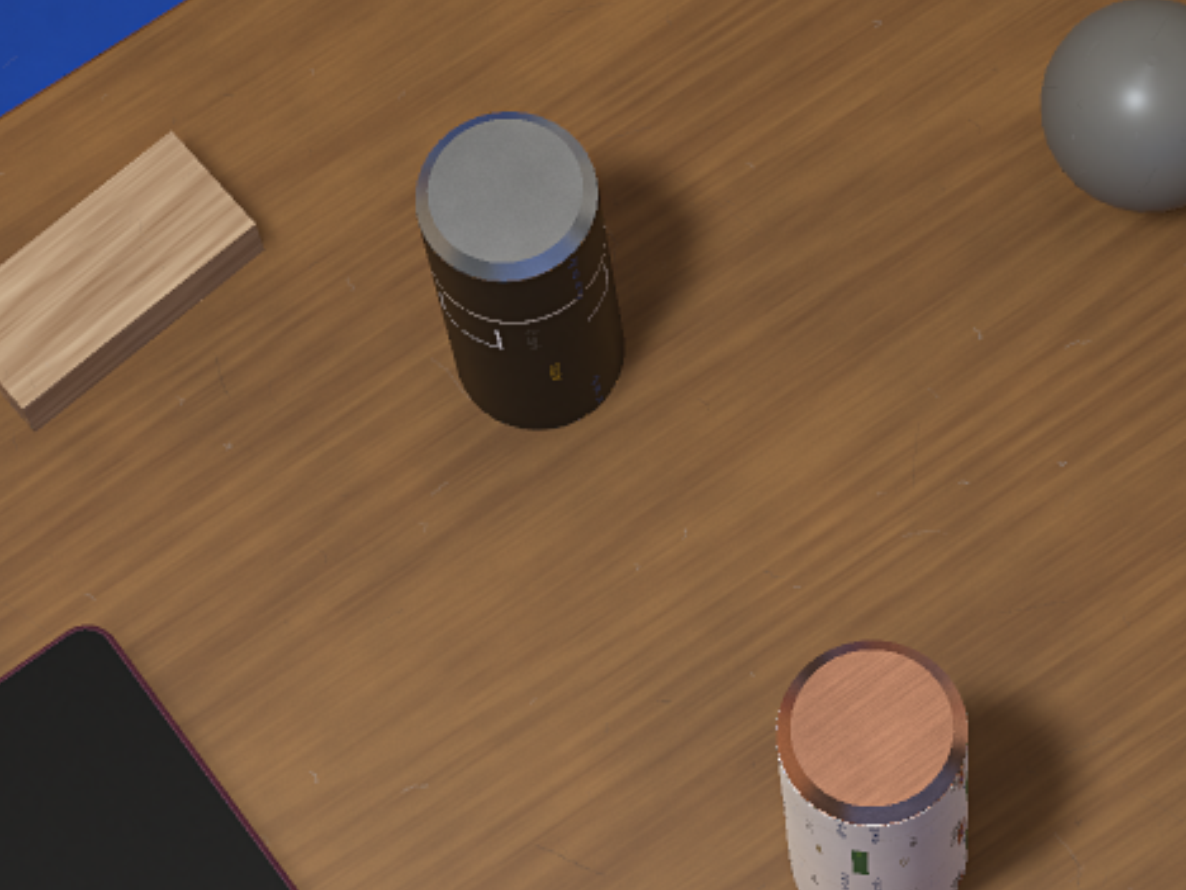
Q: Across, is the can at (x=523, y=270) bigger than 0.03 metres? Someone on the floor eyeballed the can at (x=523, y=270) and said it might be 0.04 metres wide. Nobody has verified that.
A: yep
